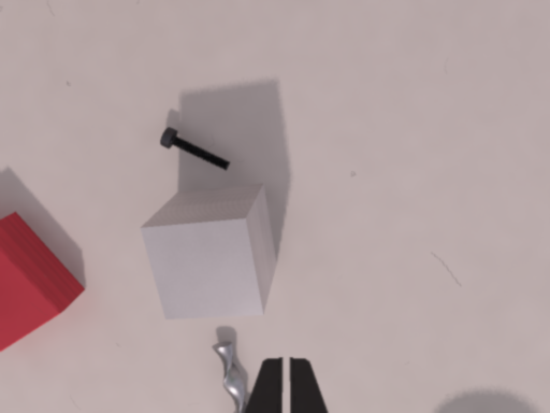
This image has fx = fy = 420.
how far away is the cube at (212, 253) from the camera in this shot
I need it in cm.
17 cm.
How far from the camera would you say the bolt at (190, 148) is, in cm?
19.4 cm.
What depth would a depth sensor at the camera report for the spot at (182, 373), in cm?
25.2 cm.
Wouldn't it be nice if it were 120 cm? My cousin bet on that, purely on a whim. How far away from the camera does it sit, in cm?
25.2 cm.
